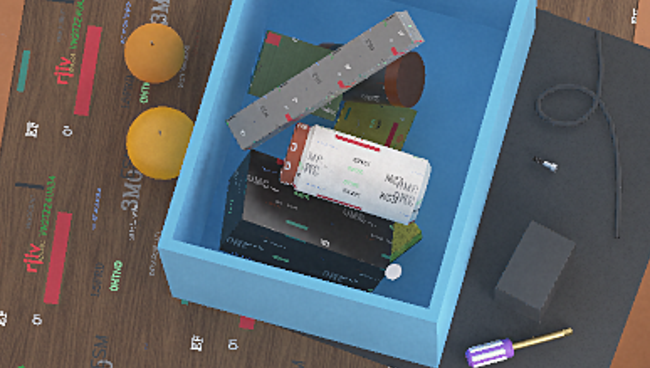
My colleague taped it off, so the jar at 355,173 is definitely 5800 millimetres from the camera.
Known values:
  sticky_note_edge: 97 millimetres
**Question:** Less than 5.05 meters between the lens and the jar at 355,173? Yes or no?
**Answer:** No.

